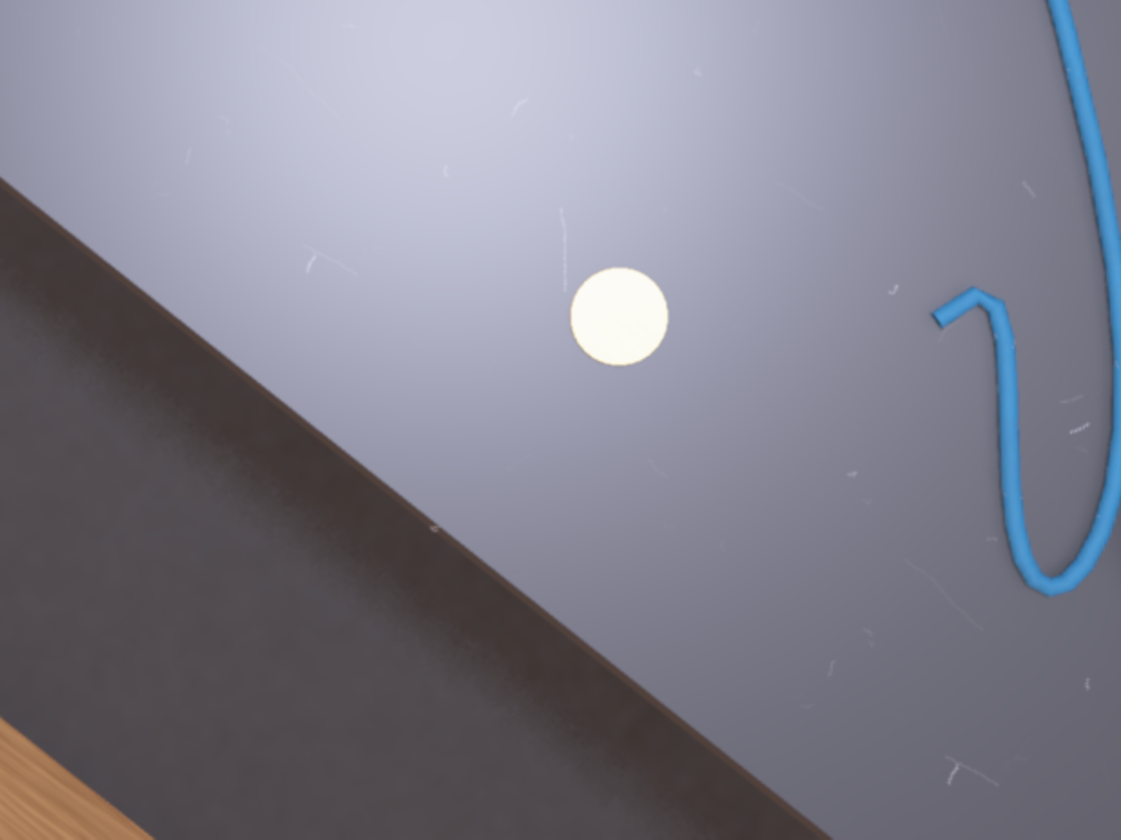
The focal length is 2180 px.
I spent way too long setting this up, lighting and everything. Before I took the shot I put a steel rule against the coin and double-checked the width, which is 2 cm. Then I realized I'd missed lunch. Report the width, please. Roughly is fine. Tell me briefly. The span of the coin from edge to edge is 2 cm.
